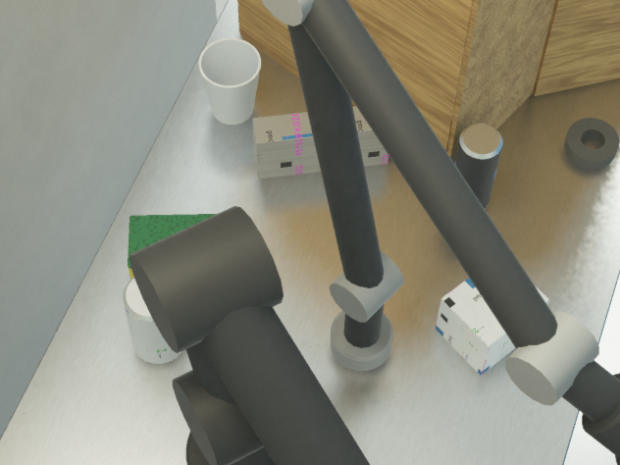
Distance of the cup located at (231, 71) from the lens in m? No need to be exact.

Estimated at 1.9 m.

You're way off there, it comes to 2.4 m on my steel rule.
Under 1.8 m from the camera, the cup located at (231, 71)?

no

